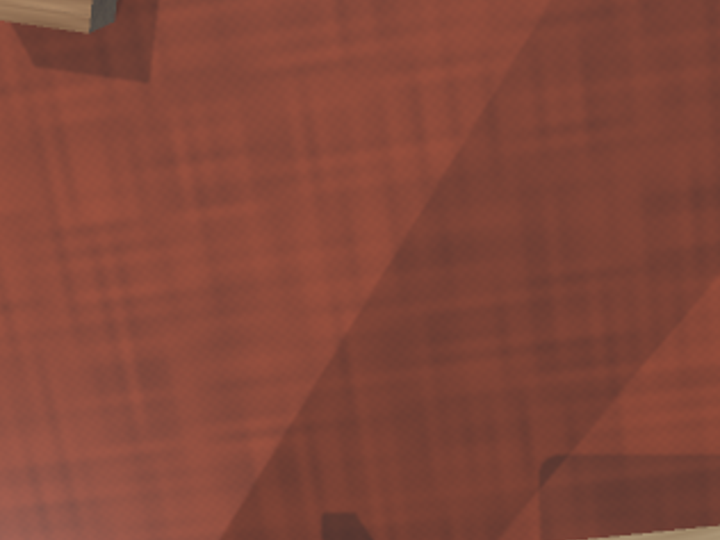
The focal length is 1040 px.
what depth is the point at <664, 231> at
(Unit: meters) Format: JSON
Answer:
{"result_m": 0.243}
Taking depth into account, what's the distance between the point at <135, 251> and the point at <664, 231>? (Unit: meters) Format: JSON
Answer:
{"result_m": 0.121}
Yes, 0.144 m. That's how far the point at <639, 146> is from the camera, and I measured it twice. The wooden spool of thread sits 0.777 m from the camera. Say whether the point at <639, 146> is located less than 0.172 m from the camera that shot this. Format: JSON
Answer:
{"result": true}
